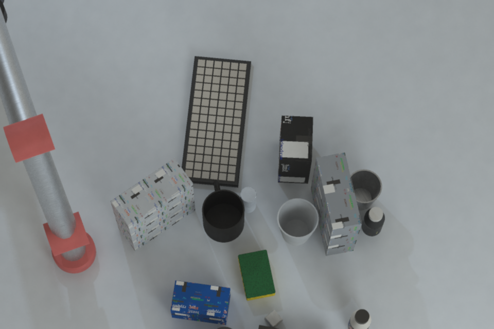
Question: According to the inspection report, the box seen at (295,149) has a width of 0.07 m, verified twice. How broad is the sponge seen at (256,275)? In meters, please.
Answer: 0.06 m

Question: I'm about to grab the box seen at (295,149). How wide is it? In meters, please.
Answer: 0.07 m

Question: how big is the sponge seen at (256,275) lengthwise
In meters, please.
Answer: 0.1 m

